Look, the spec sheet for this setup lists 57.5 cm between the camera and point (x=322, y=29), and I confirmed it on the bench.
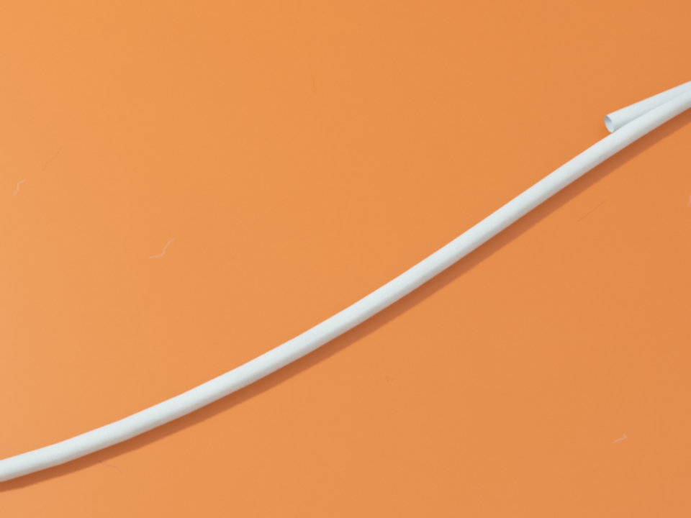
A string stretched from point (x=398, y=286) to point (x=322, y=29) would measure 11.8 cm.
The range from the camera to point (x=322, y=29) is 57.5 cm.
